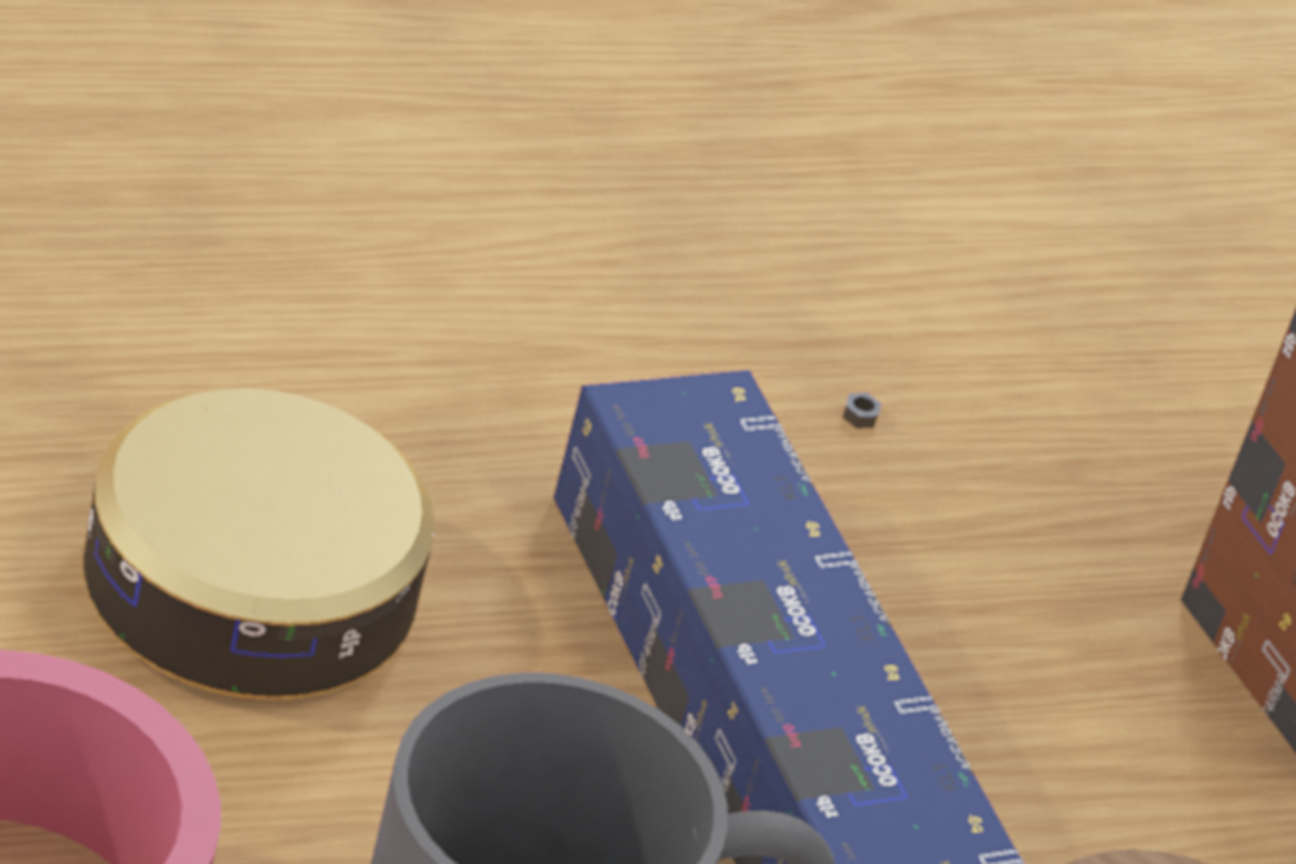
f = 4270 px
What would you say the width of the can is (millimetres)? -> 83
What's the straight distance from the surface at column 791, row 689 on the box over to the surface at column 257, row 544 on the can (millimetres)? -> 136
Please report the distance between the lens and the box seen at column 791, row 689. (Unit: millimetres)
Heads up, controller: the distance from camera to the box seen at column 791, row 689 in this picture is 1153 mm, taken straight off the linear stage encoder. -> 1153
